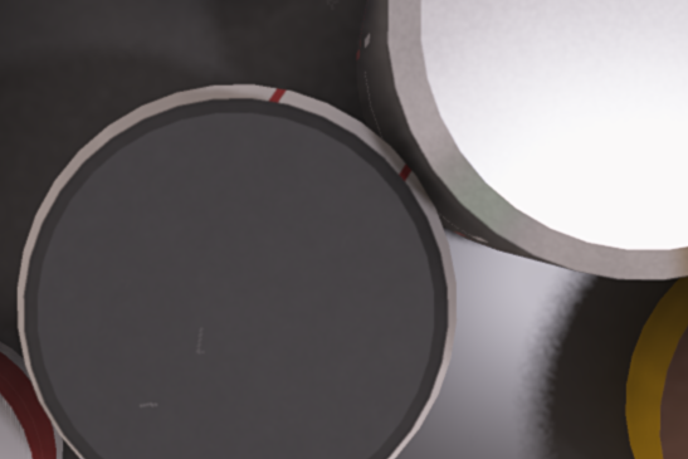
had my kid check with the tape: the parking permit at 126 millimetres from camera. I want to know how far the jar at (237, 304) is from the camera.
348 millimetres
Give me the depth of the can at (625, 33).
338 millimetres
